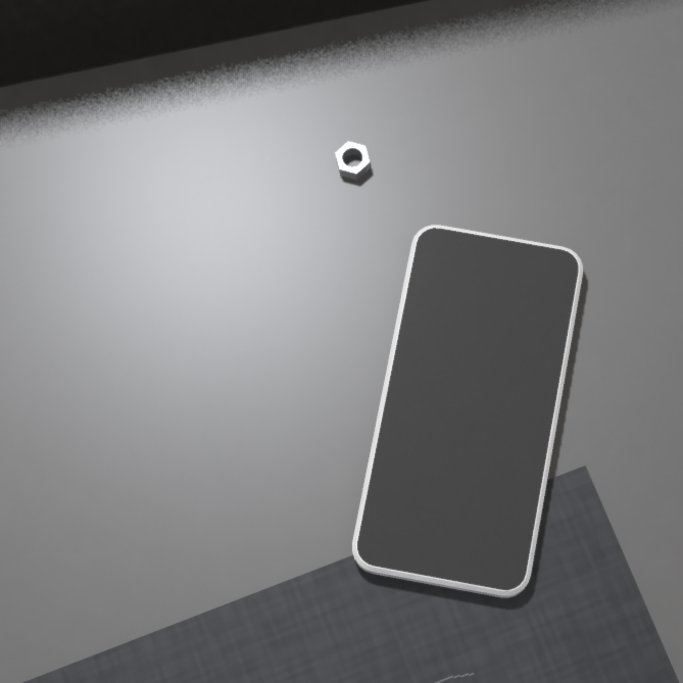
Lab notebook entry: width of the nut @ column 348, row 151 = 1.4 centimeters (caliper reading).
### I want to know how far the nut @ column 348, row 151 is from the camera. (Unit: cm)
approximately 63.9 centimeters

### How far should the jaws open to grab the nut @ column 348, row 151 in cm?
1.4 centimeters

